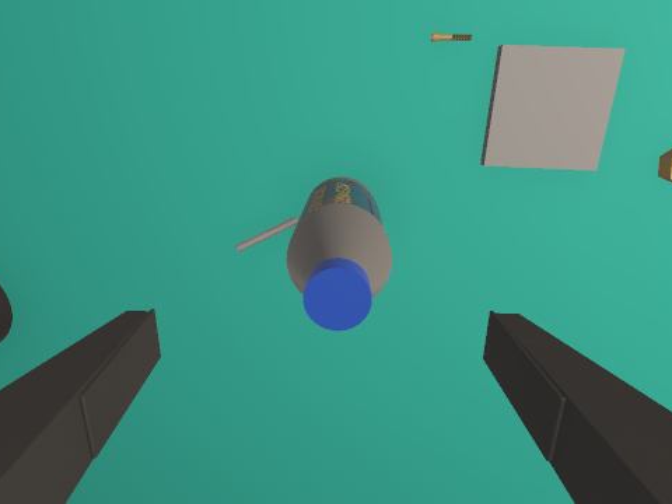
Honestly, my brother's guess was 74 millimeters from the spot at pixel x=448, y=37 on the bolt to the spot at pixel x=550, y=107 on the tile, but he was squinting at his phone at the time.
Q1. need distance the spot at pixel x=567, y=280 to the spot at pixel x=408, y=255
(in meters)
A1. roughly 0.132 metres

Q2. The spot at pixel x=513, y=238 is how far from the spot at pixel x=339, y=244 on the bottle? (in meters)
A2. It's about 0.2 metres.

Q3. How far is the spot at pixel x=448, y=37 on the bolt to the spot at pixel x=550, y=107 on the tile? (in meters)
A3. Straight line: 0.088 metres.

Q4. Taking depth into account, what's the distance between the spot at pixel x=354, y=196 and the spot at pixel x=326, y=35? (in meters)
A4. Around 0.127 metres, point to point.

